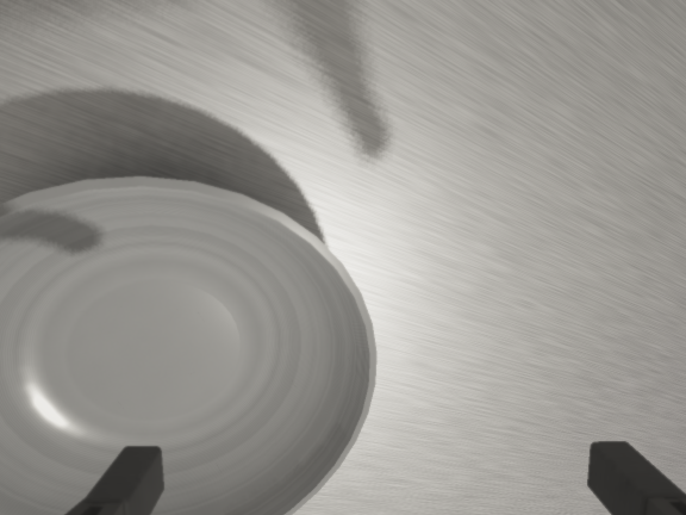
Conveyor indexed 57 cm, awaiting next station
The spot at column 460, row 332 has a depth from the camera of 25 cm.
